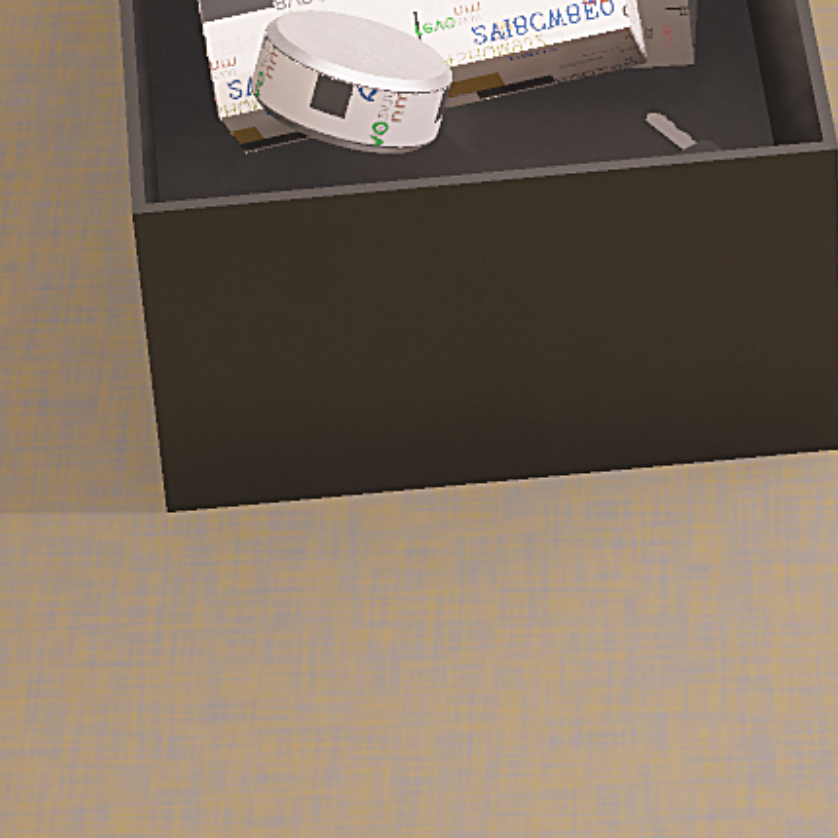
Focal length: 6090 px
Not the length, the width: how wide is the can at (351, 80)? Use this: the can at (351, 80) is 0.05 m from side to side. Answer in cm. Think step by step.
Physical size = 5.0 cm (as stated)
So the width is 5.0 cm.
